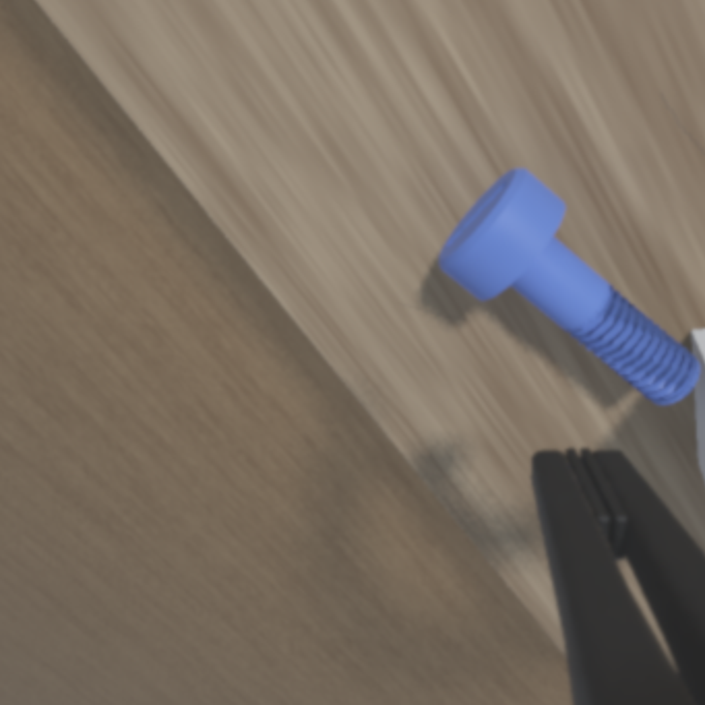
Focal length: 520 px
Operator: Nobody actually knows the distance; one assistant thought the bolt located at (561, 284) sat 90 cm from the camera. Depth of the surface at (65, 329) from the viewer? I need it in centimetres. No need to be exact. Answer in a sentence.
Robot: Its depth is about 138 cm.
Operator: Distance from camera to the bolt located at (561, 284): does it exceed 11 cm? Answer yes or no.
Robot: Yes
